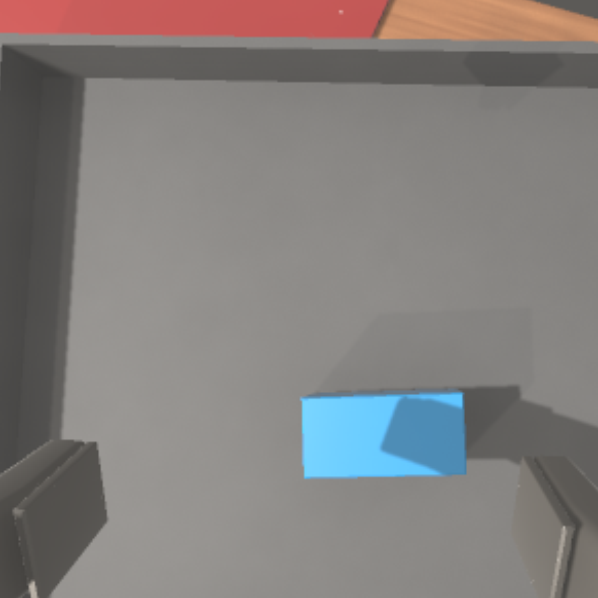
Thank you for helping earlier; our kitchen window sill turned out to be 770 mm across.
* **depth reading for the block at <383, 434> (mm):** 176
